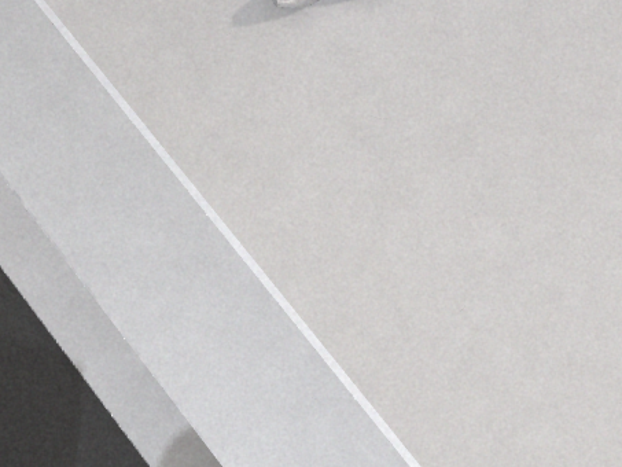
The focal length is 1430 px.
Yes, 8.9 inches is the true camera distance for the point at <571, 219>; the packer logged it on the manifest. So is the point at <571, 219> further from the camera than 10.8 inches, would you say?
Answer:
No.
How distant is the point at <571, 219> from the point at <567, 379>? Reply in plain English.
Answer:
A string stretched from the point at <567, 379> to the point at <571, 219> would measure 1 inch.
